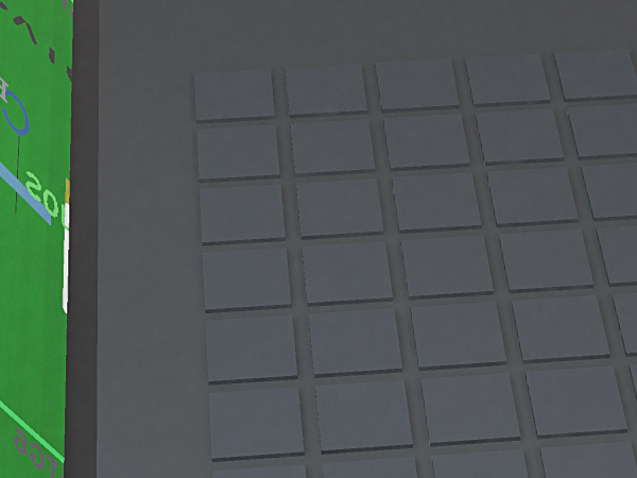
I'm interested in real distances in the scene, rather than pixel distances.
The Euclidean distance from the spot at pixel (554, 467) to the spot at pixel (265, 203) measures 8.8 centimeters.
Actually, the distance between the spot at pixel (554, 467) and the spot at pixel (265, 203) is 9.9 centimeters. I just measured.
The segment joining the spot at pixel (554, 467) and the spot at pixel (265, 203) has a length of 9.9 centimeters.
